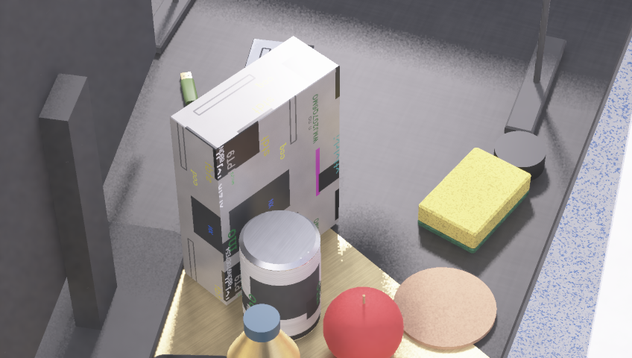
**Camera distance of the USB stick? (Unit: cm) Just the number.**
175

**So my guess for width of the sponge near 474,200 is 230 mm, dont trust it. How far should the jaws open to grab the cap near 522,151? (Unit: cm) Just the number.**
6

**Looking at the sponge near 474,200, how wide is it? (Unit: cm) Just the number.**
7

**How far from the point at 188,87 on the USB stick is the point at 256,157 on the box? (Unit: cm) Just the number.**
33

